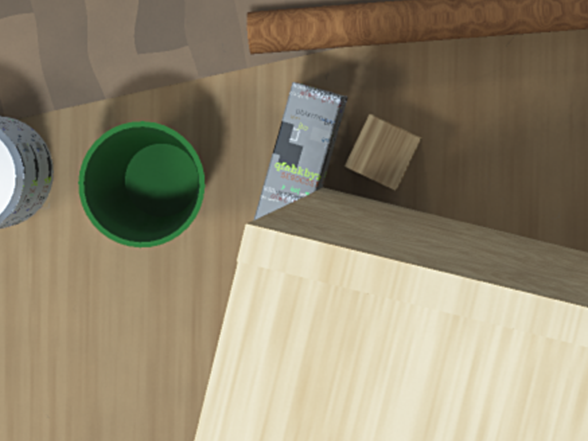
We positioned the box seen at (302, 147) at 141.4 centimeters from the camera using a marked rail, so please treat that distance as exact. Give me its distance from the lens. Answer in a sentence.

The distance from the camera to the box seen at (302, 147) is 141.4 centimeters.

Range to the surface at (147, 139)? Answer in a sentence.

In camera coordinates, the surface at (147, 139) has a depth of 145 centimeters.

